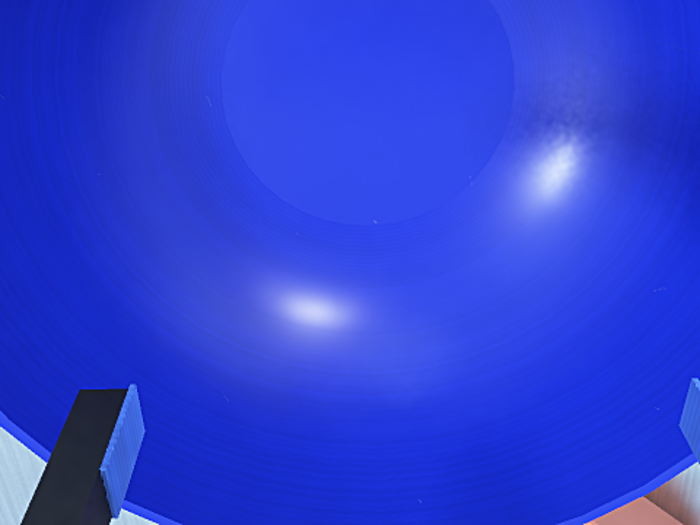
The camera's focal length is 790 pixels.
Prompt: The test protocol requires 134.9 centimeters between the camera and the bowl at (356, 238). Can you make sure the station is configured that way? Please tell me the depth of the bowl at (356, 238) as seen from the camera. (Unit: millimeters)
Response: 236

